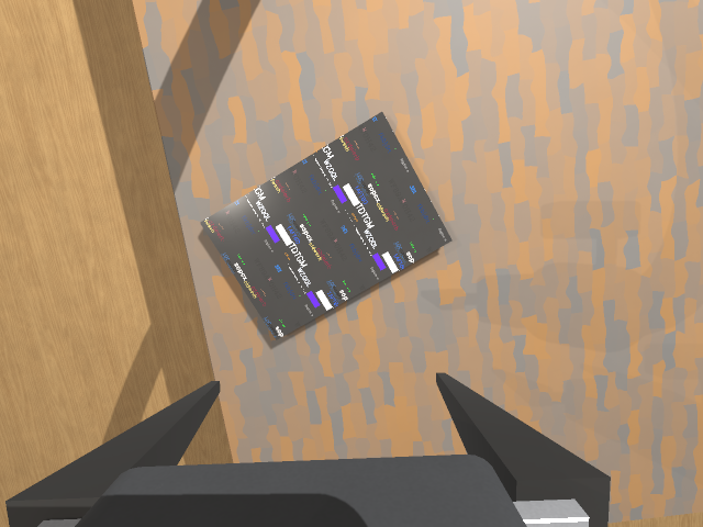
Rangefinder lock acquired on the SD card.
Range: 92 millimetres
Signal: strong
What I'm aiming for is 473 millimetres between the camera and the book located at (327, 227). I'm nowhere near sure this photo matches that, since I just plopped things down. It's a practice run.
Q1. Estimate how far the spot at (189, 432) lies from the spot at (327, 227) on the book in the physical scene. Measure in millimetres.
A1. 305 millimetres.

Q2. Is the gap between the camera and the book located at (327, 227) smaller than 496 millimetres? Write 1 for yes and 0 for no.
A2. 1

